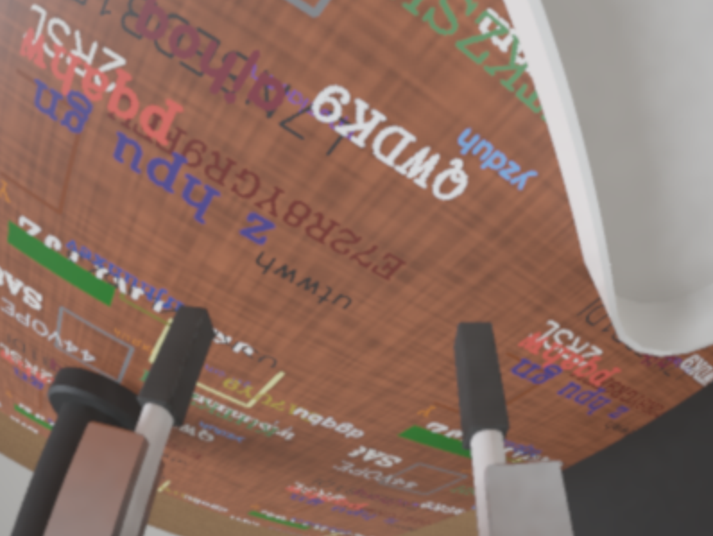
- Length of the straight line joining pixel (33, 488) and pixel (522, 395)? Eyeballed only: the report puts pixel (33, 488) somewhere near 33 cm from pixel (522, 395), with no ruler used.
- 31.6 cm
